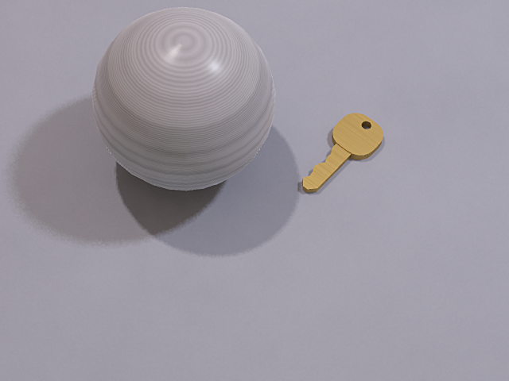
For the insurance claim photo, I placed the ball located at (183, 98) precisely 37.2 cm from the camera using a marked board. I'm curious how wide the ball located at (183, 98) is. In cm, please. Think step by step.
Depth ≈ 37.2 cm (your figure)
Opposite edges: (92, 98), (274, 98)
Span in the image = 274 − 92 = 182 px
Focal length ≈ 1050 px
Actual span = depth × span in the image ÷ focal length = 37.2 × 182 ÷ 1050 = 6.4 cm
